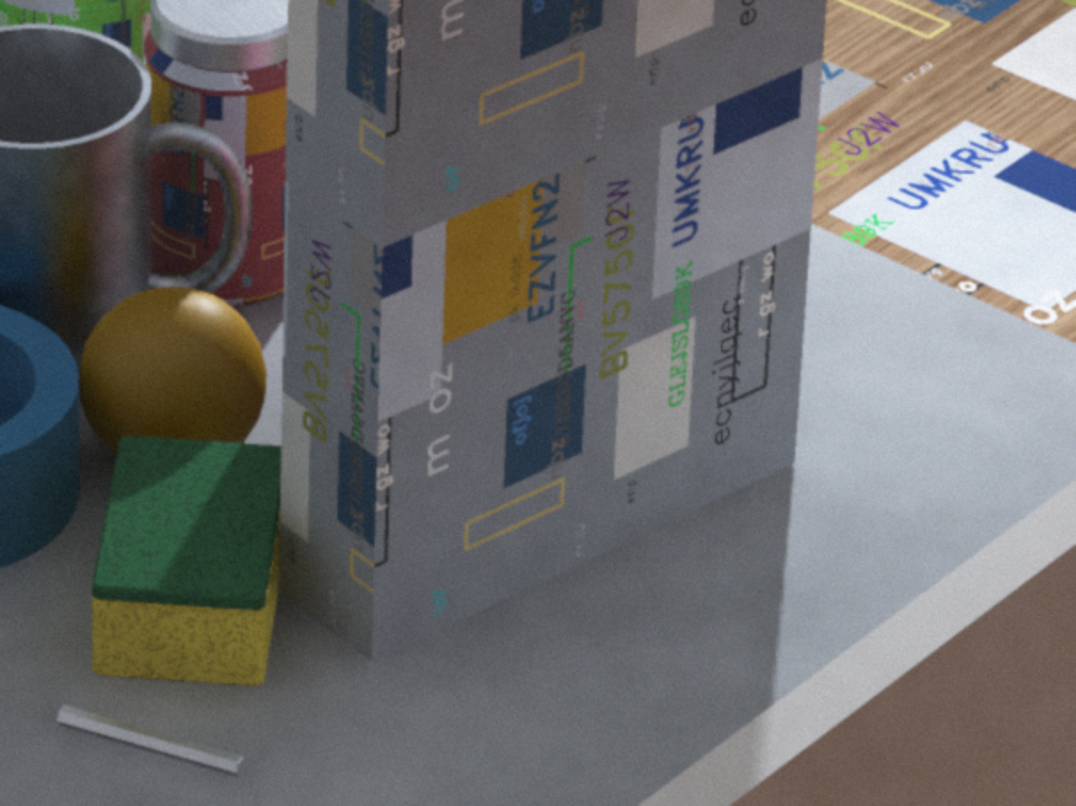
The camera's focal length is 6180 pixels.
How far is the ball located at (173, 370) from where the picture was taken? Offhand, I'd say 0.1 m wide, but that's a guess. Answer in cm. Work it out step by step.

Real size ≈ 6.5 cm
Opposite edges: (79, 377), (263, 358)
Apparent size = √((263 − 79)² + (377 − 358)²) = 185 px
Distance = focal length × real size ÷ apparent size = 6180 × 6.5 ÷ 185 = 217.1 cm
